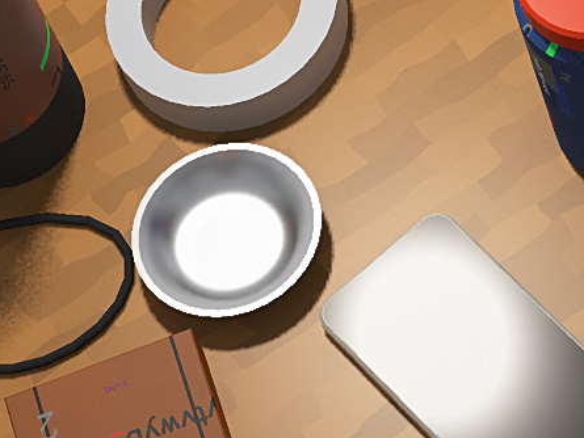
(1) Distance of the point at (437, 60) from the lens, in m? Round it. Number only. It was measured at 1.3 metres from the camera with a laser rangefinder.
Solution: 1.3
